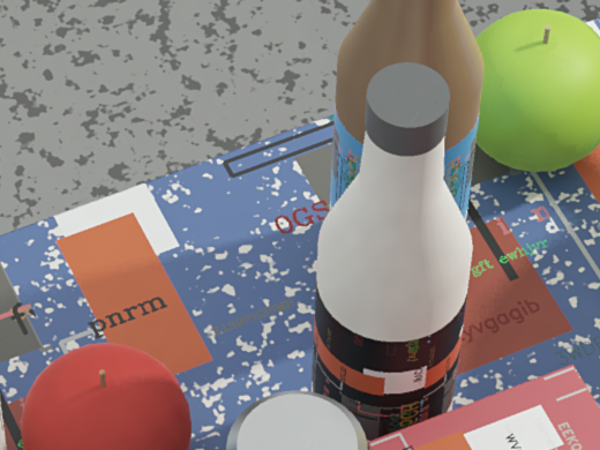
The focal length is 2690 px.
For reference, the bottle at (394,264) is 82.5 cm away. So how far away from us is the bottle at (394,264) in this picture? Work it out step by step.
Distance from the camera = 82.5 cm (your figure)
No estimate is needed, so the answer is 82.5 cm.
